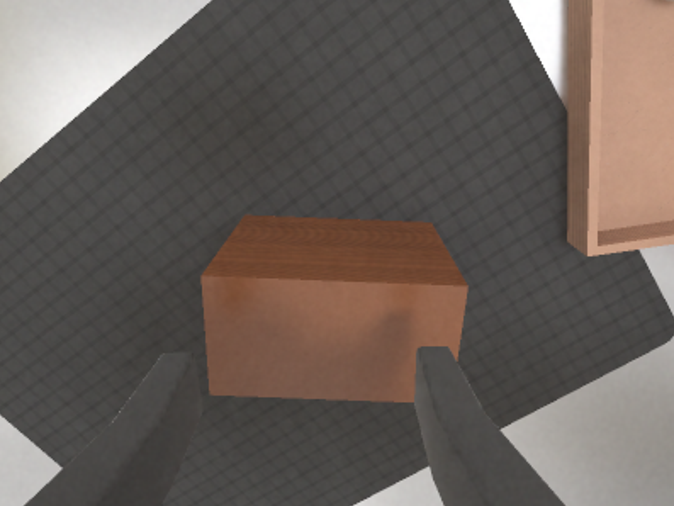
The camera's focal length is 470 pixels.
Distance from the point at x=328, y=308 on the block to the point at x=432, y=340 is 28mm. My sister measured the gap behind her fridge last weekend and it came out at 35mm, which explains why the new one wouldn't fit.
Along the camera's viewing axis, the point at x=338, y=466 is 205mm out.
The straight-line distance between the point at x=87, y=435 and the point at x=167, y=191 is 116mm.
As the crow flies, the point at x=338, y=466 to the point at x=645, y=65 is 187mm.
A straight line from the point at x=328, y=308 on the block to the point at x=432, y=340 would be 28mm long.
